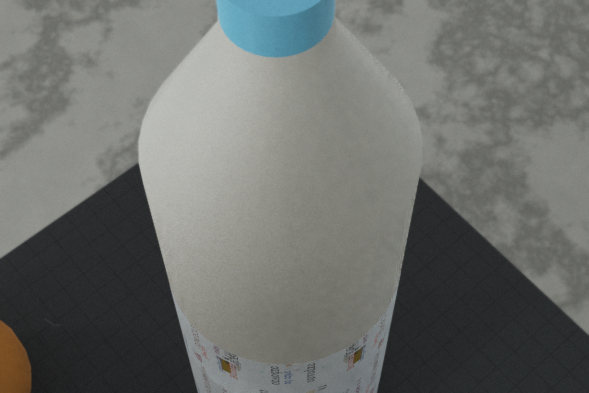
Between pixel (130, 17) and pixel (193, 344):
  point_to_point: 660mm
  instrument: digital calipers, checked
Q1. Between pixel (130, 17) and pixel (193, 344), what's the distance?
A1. 660mm.

